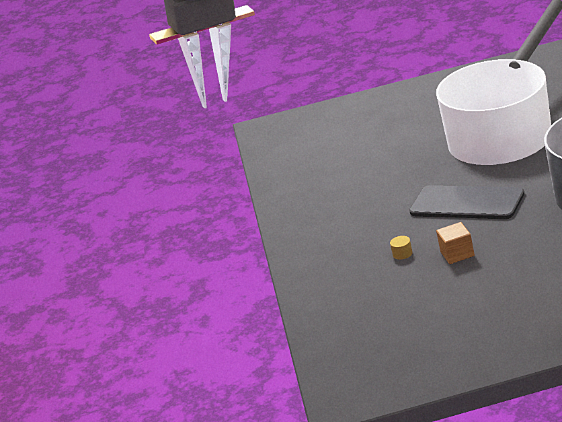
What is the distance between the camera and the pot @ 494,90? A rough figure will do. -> 2.5 m.
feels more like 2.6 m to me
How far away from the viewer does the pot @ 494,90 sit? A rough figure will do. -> 2.5 m.
